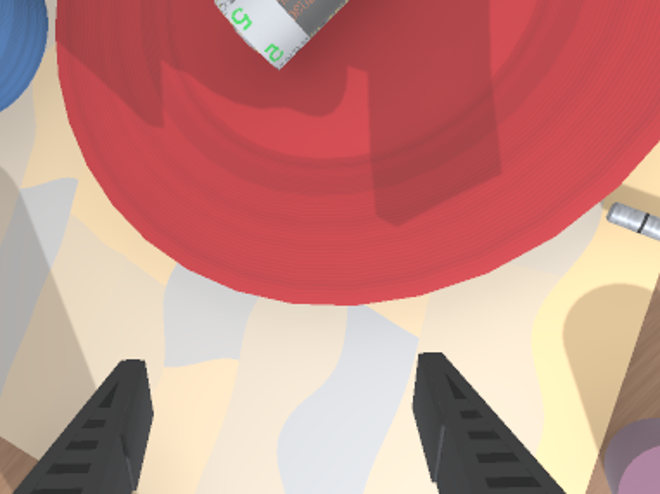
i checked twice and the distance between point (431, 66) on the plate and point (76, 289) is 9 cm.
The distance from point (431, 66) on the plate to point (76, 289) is 9 cm.
